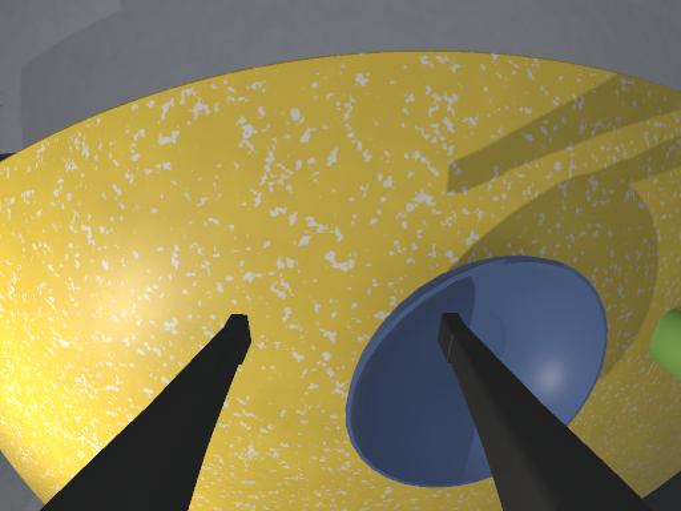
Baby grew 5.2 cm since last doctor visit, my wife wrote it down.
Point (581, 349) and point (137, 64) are 132.8 cm apart.
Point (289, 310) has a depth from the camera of 23.6 cm.
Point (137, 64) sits 86.9 cm from the camera.
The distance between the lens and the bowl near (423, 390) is 25.4 cm.
